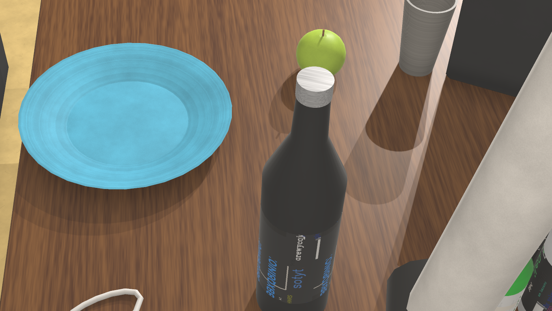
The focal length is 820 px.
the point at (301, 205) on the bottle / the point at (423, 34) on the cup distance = 43.7 centimetres.
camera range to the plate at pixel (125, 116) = 103 centimetres.
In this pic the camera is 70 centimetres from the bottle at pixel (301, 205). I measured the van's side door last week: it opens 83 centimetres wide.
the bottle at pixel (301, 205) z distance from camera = 70 centimetres.
